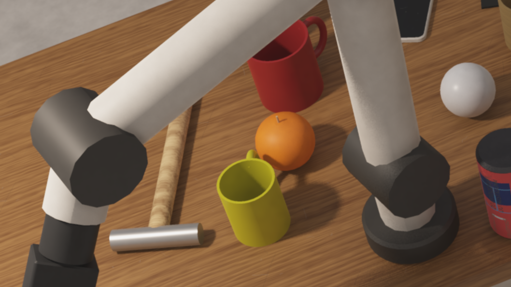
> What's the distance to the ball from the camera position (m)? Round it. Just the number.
1.8
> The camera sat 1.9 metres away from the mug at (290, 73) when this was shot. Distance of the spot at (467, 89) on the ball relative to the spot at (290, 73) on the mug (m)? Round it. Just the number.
0.2
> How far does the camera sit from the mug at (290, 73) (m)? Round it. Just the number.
1.9
